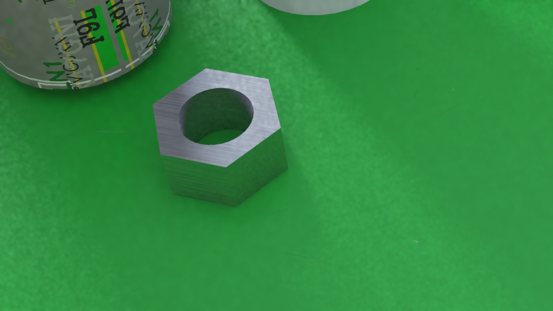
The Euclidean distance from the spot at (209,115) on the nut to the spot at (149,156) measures 1 inch.
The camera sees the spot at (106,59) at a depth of 15.7 inches.
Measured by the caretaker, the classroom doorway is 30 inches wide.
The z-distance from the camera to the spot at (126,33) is 15.6 inches.
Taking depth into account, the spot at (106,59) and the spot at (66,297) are 3.5 inches apart.
